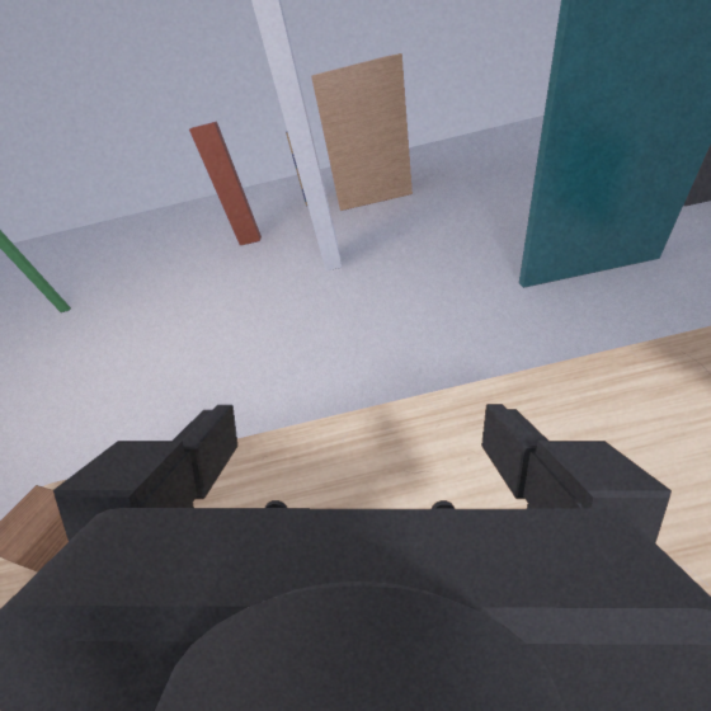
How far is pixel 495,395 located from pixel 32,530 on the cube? 27.5 cm.
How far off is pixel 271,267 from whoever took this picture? 214.7 cm.
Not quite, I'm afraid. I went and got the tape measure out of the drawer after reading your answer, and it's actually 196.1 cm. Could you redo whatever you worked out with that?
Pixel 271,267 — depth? 196.1 cm.
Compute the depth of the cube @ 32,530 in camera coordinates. 15.9 cm.
